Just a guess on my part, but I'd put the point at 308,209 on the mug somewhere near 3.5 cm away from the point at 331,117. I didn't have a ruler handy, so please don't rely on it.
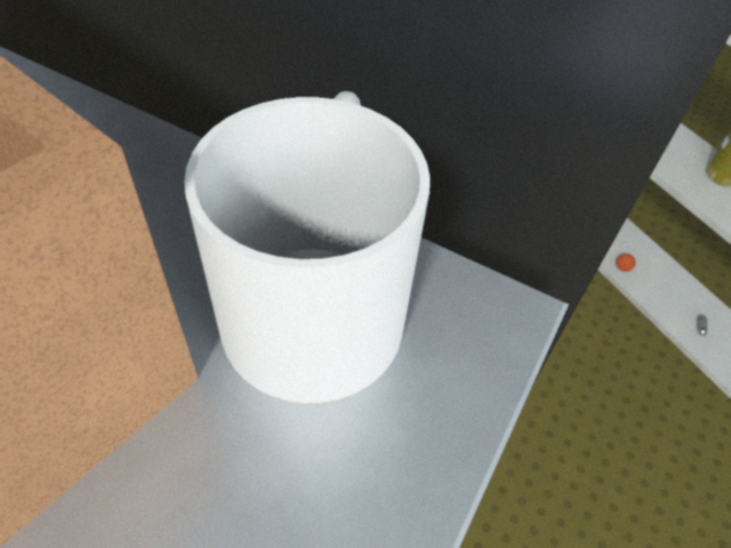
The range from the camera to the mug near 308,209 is 26.6 cm.
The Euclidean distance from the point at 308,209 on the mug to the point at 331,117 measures 5 cm.
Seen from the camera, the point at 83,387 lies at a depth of 19.5 cm.
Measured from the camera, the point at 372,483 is 22.7 cm away.
